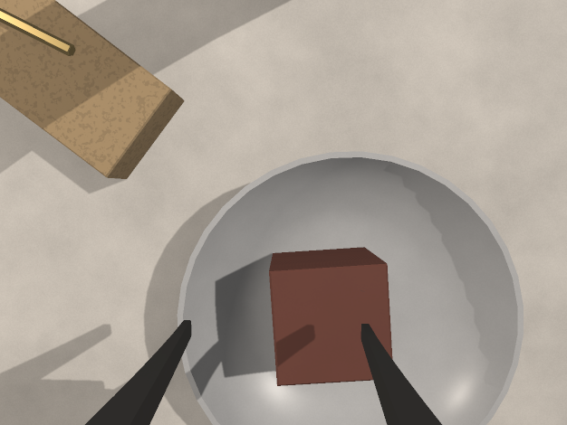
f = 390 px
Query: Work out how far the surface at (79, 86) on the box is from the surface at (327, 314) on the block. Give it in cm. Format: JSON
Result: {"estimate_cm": 17.1}
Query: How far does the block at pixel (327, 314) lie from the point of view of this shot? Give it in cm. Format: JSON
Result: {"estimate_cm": 17.8}
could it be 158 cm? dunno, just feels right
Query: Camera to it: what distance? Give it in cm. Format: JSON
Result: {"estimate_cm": 17.8}
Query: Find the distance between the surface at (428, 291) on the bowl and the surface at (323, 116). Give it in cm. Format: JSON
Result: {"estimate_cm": 12.1}
